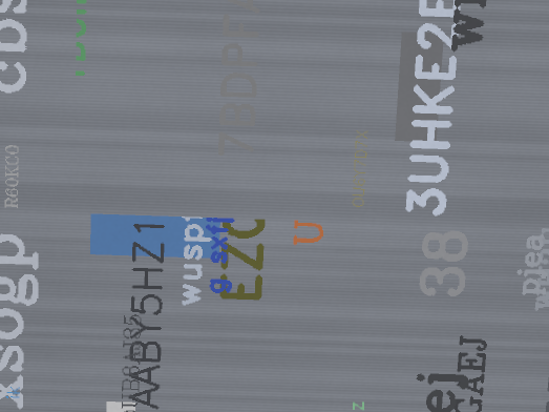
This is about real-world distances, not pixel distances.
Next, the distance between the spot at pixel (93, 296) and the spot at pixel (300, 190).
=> 0.042 m
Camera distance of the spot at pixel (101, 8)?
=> 0.41 m
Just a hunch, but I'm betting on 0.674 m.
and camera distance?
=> 0.41 m
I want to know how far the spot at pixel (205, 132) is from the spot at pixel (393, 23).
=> 0.038 m
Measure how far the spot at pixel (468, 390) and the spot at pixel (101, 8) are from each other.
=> 0.098 m
